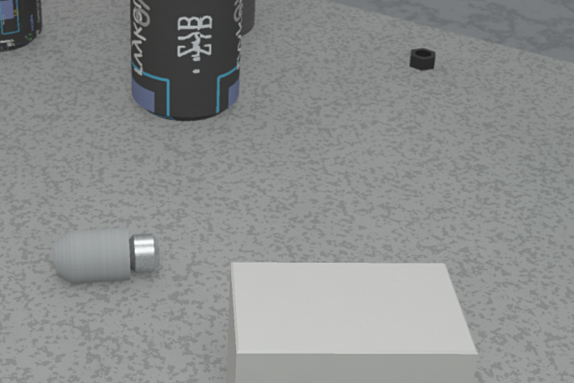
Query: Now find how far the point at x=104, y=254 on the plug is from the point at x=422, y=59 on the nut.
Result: 30.2 cm
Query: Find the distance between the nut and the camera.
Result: 69.5 cm
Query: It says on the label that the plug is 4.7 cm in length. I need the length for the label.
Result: 4.7 cm
